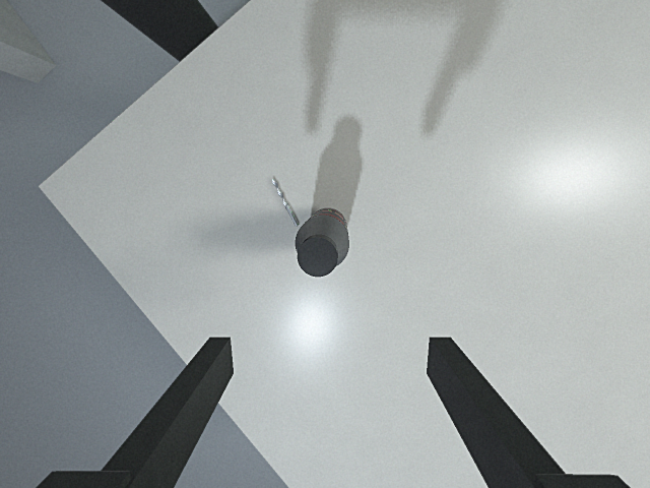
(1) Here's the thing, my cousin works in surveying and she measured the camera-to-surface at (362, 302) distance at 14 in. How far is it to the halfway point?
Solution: That comes to 7 in.
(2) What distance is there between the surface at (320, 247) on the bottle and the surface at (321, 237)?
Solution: Straight line: 0.3 in.
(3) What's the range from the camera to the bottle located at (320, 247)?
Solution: 7.3 in.
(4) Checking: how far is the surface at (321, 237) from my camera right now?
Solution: 7.4 in.
